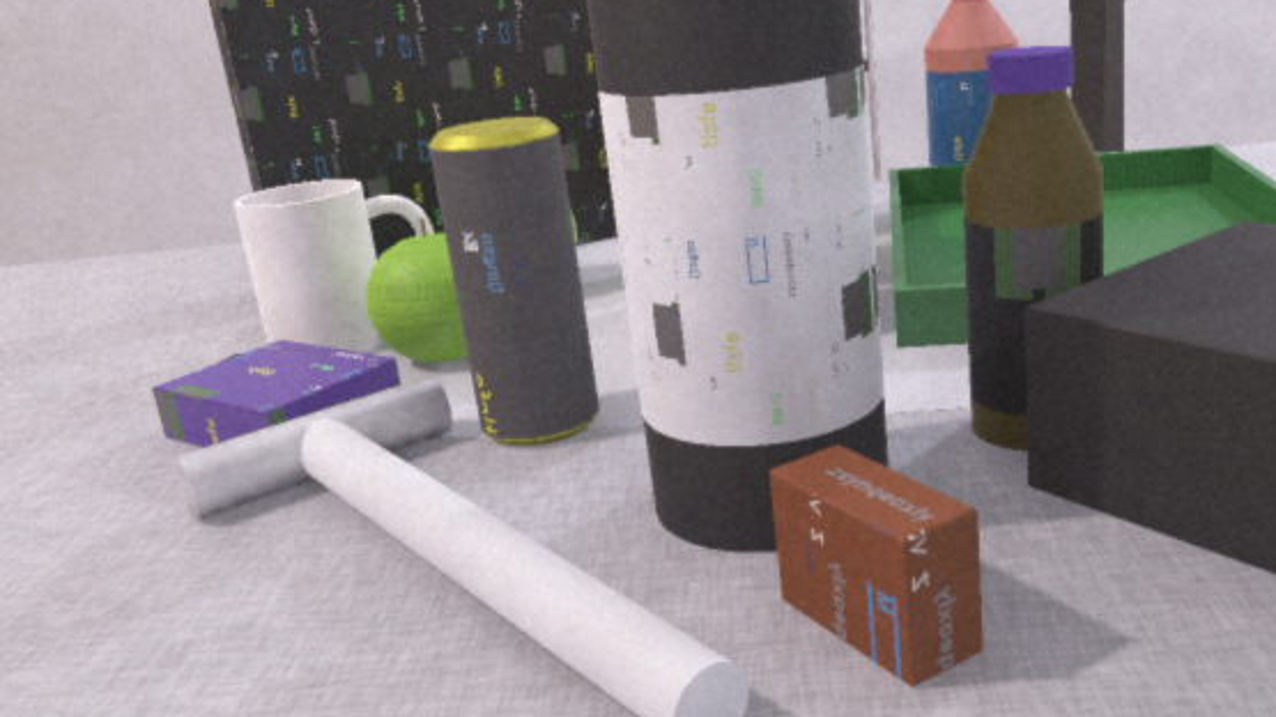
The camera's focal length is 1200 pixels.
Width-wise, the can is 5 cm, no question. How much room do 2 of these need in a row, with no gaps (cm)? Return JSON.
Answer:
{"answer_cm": 10}
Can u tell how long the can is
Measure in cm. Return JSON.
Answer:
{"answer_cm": 13.4}
